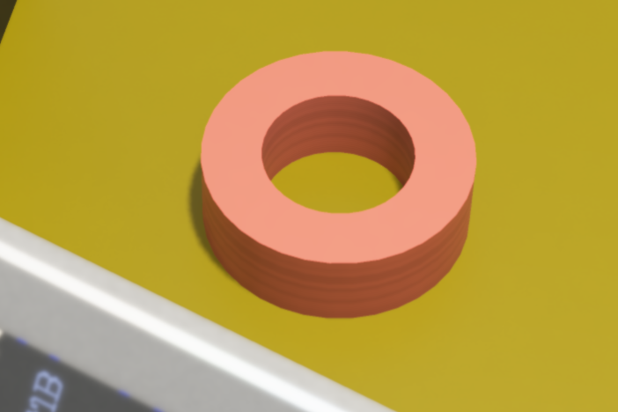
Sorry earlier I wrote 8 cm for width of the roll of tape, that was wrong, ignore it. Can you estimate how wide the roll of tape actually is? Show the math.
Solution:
Depth ~ 47.0 cm
Edges: (202, 185), (473, 185)
Size in pixels = 473 - 202 = 271 px
Focal length ~ 2290 px
Real size = depth * size in pixels / focal length = 47.0 * 271 / 2290 = 5.6 cm
